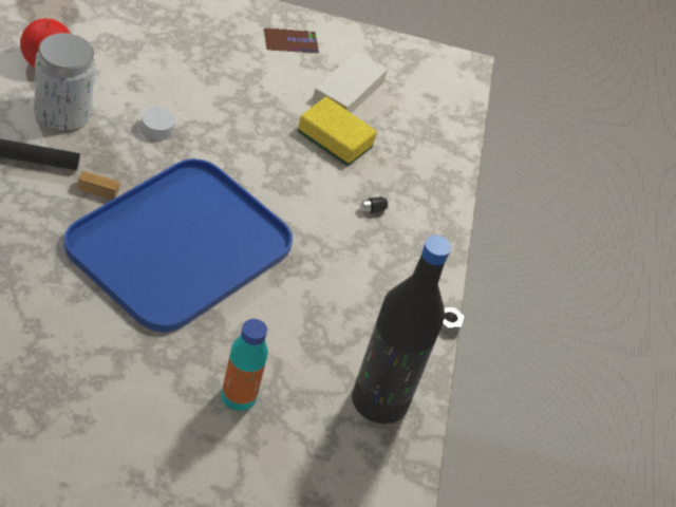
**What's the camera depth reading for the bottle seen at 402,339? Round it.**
1.6 metres.

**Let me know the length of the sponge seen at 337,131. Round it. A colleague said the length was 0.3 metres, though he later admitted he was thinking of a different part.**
0.1 metres.

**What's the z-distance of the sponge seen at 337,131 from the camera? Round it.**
2 metres.

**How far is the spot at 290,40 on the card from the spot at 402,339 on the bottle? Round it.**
0.8 metres.

